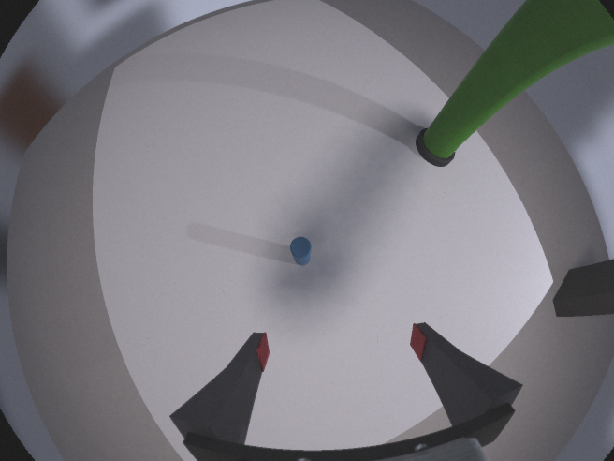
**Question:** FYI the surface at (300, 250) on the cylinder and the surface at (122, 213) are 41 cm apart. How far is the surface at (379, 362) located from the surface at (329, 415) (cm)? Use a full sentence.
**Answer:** The vector from the surface at (379, 362) to the surface at (329, 415) has a length of 12.4 cm.

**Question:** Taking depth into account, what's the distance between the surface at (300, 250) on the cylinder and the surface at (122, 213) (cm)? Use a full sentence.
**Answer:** Measured point to point, the surface at (300, 250) on the cylinder and the surface at (122, 213) are 41 cm apart.

